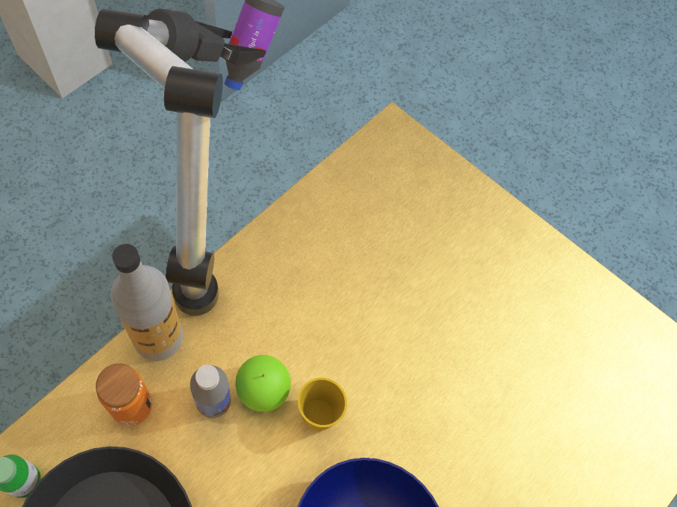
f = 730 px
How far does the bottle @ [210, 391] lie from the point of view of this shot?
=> 952 mm
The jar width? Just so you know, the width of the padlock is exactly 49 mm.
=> 58 mm
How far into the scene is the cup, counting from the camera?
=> 1051 mm
